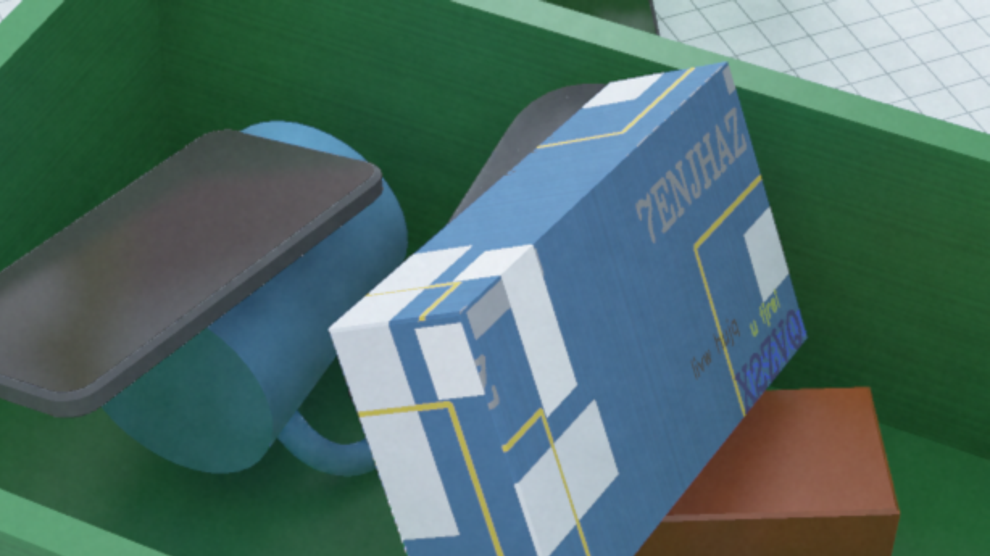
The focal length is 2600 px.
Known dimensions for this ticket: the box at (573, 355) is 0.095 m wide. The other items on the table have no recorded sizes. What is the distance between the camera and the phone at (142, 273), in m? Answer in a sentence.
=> The camera sees the phone at (142, 273) at a depth of 0.74 m.
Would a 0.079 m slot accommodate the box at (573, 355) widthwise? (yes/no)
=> no
